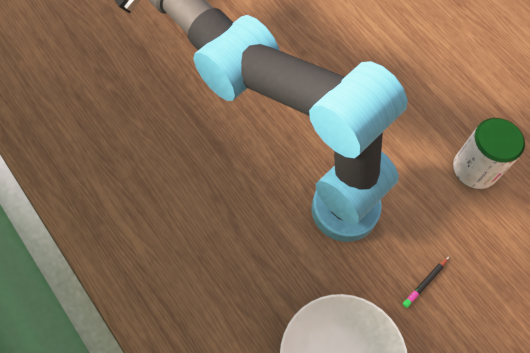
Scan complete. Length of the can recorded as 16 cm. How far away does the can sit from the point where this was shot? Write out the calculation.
True span = 16.0 cm (your figure)
Endpoints: (460, 181), (514, 124)
Span in pixels = sqrt((514 - 460)**2 + (181 - 124)**2) = 79 px
Focal length ~ 640 px
Distance from the camera = focal length * true span / span in pixels = 640 * 16.0 / 79 = 129.6 cm
